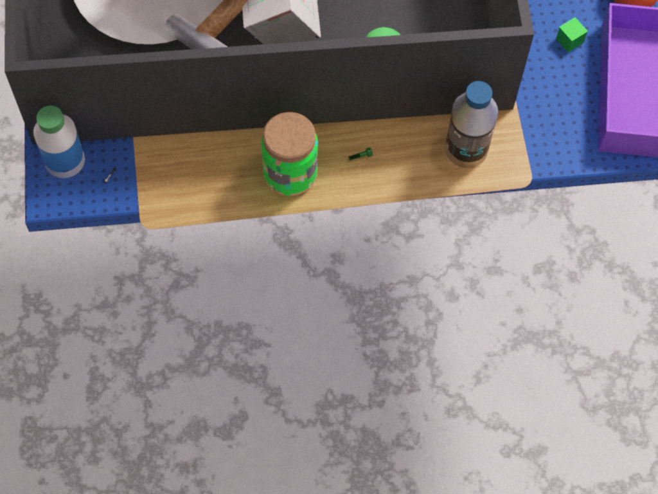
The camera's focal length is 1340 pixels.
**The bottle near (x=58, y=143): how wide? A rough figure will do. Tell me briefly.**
Roughly 5 centimeters.

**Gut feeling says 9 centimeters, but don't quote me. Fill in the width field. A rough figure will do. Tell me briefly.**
5 centimeters

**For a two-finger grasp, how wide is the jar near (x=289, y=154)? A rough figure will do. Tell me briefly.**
Somewhere near 6 centimeters.

